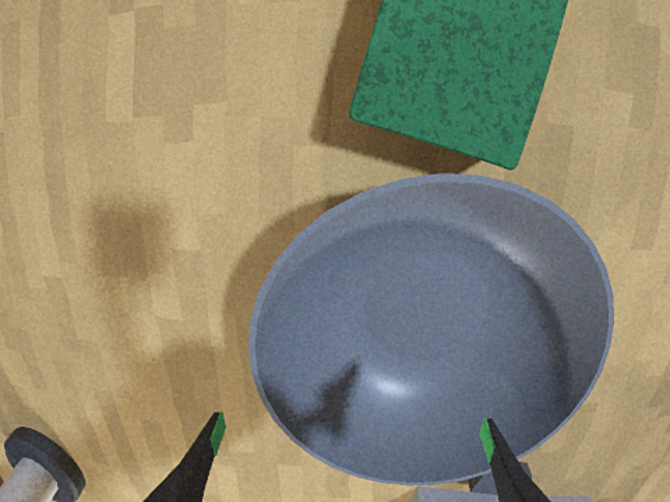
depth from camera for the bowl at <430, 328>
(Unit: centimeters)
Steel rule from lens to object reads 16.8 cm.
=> 16.8
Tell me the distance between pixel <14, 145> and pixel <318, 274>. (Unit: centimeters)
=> 15.4
